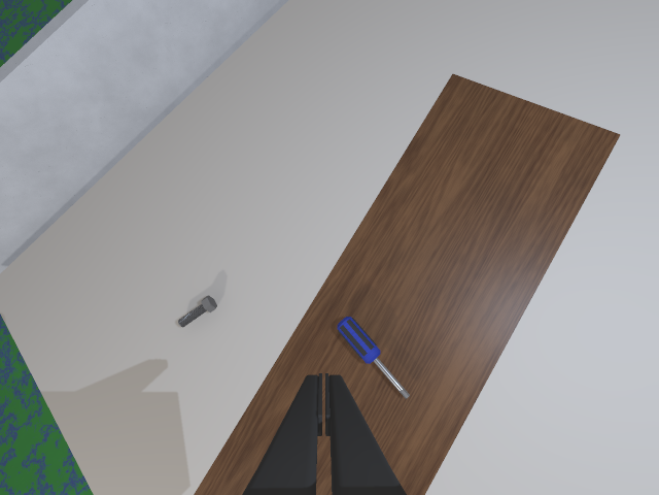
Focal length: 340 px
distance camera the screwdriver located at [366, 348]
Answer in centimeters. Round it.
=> 37
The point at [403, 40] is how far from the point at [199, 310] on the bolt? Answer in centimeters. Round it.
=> 46
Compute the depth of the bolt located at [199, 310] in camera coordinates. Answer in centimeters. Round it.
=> 43
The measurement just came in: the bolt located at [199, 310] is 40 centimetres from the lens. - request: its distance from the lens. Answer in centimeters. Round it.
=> 40
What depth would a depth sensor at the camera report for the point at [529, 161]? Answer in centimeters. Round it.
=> 38
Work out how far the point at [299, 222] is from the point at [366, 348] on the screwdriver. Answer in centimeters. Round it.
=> 17
